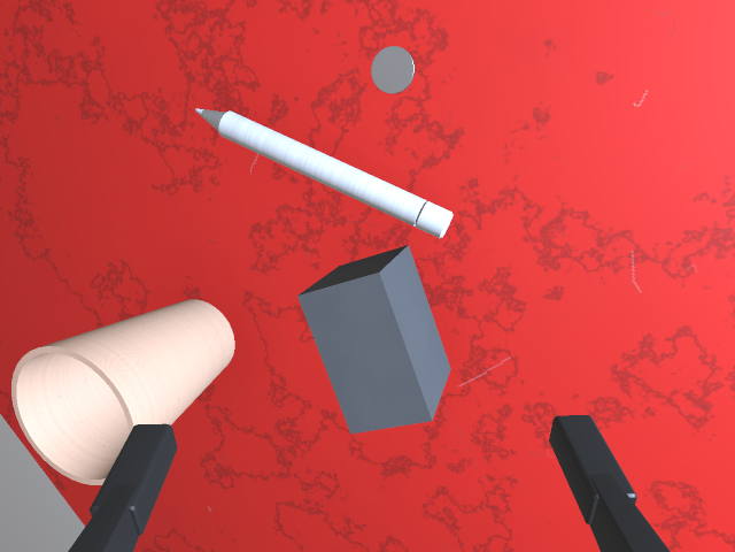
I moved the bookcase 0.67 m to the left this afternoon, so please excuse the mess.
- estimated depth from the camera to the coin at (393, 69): 0.233 m
